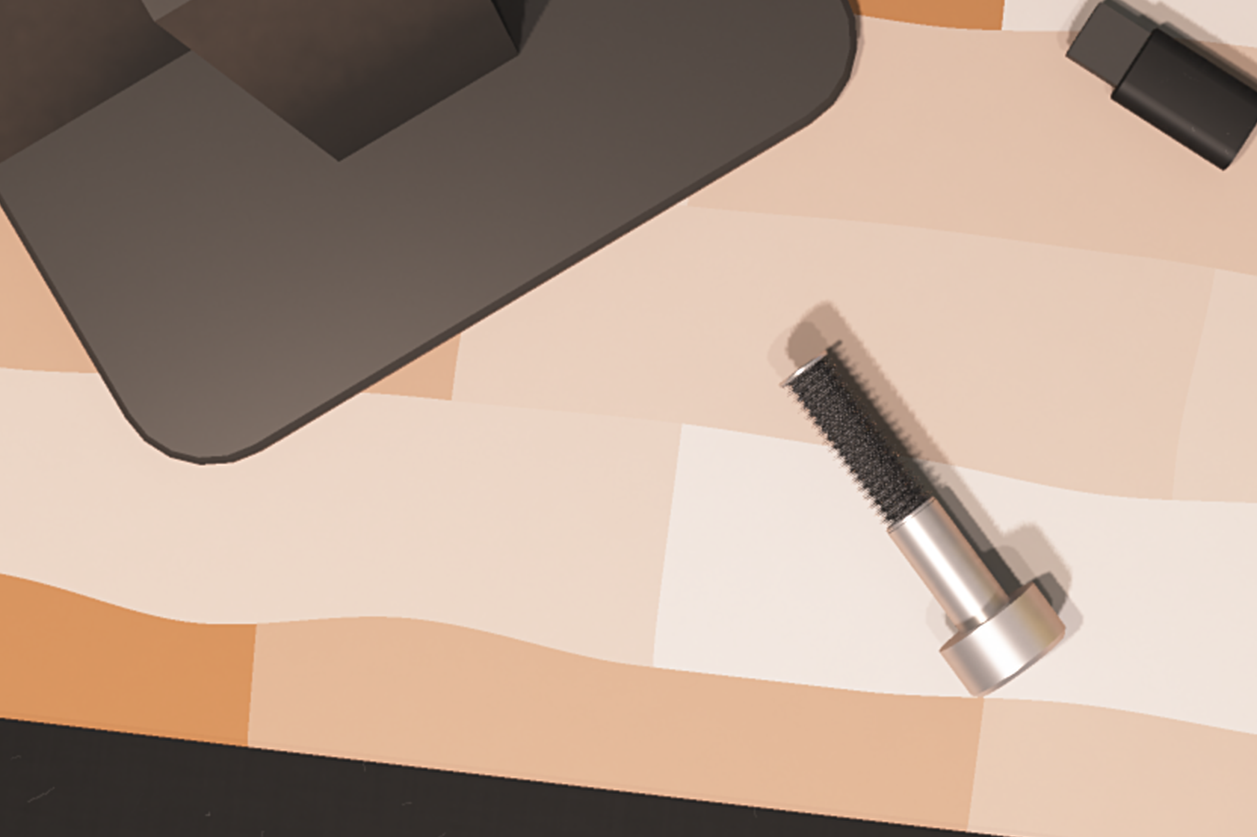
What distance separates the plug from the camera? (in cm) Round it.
83 cm
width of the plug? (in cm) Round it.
2 cm
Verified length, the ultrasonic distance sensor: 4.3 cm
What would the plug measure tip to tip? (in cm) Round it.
5 cm
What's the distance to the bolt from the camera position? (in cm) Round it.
81 cm
